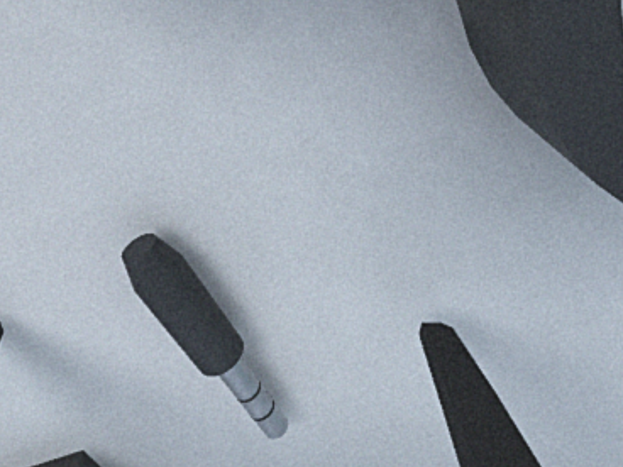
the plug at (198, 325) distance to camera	10cm
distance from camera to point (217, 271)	10.7cm
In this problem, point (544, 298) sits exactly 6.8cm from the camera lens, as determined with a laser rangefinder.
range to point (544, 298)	6.8cm
